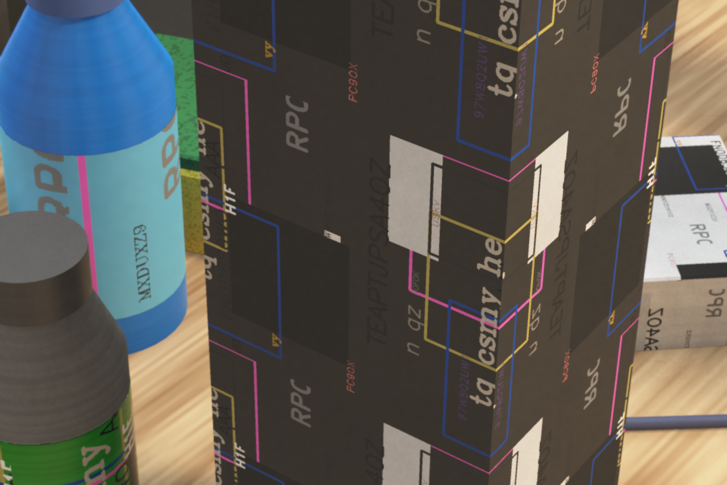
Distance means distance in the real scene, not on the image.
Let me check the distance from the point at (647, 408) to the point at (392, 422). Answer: roughly 18.1 cm
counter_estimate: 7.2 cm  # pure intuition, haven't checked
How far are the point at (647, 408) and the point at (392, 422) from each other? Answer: roughly 18.1 cm
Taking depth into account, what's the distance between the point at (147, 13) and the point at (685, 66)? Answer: roughly 22 cm
